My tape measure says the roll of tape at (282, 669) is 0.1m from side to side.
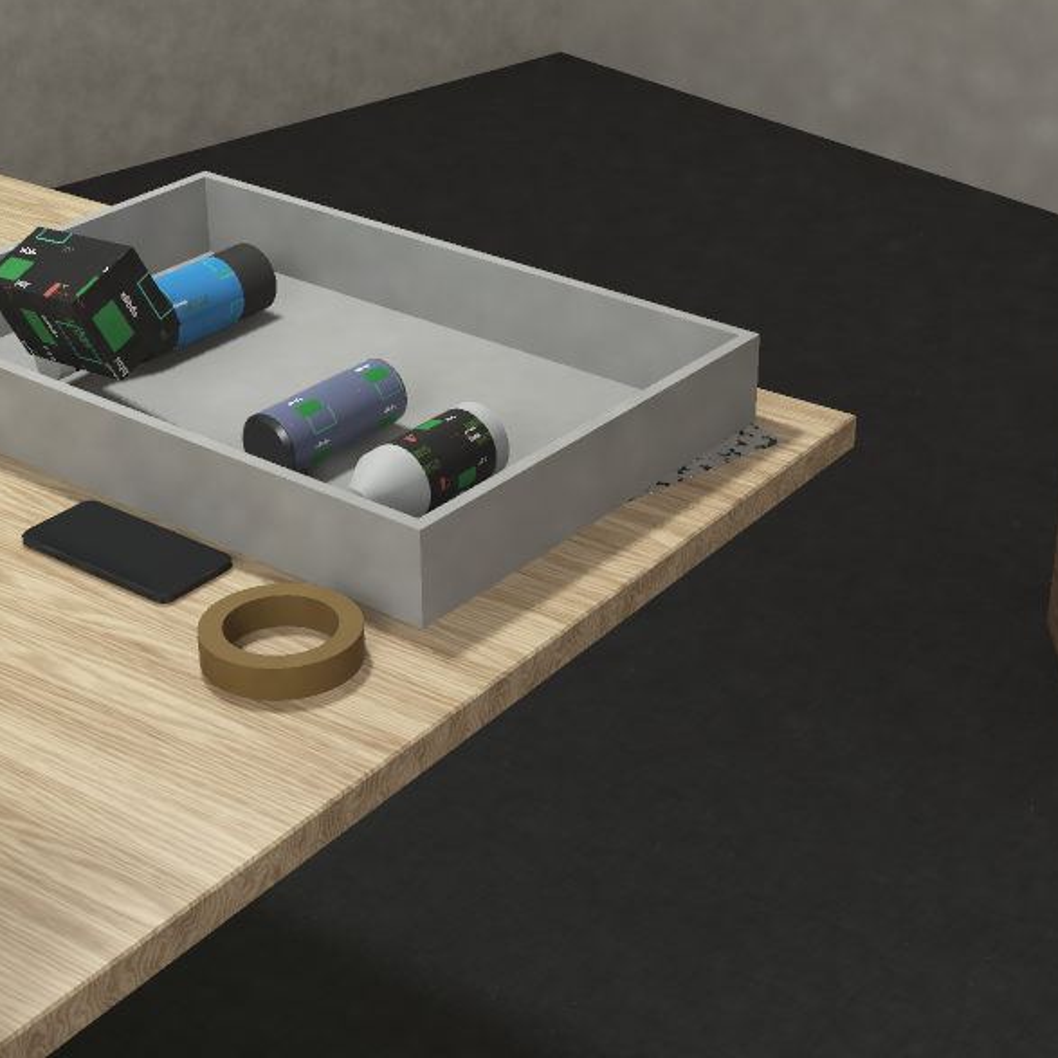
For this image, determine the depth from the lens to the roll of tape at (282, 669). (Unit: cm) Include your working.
True span = 10.0 cm (given)
Edge pixels: (199, 642), (363, 642)
Apparent span = 363 - 199 = 164 px
Focal length ≈ 2330 px
Distance = focal length · true span / apparent span = 2330 · 10.0 / 164 = 142.1 cm
